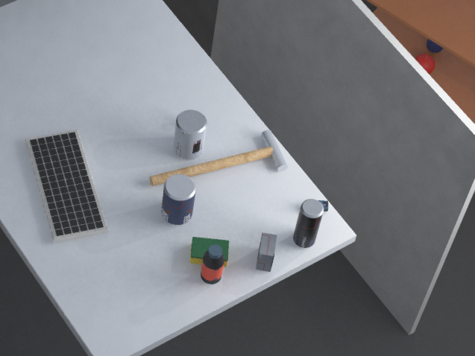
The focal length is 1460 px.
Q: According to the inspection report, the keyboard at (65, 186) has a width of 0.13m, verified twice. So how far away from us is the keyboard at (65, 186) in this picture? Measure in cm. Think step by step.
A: Physical size = 13.0 cm (as stated)
Opposite edges: (39, 193), (92, 178)
Size in pixels = sqrt((92 - 39)^2 + (193 - 178)^2) = 55 px
Depth = focal length * physical size / size in pixels = 1460 * 13.0 / 55 = 345.1 cm
